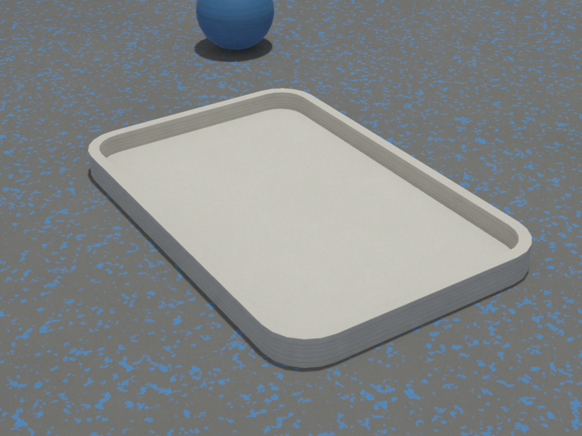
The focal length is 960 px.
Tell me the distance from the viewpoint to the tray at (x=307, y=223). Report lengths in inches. It's 14.7 inches away.
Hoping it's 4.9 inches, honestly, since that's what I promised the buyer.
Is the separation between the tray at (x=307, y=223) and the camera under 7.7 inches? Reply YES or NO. NO
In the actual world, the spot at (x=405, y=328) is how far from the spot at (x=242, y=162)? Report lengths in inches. About 5.1 inches.
